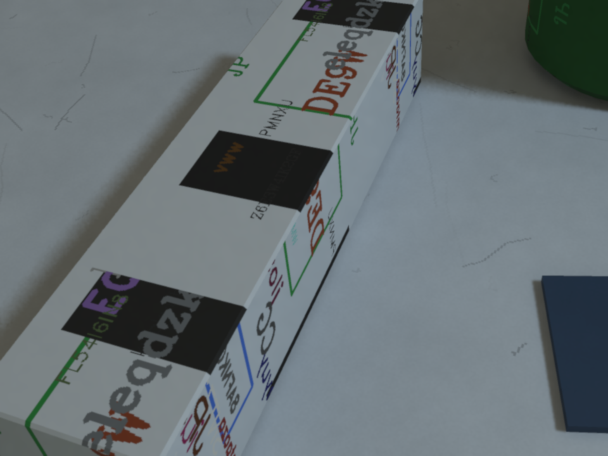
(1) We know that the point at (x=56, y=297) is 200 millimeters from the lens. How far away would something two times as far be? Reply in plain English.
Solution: That comes to 400 millimeters.
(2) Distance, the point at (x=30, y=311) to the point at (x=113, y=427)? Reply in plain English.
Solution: It comes to 99 millimeters.
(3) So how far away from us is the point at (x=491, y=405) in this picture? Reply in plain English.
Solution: 217 millimeters from the camera.
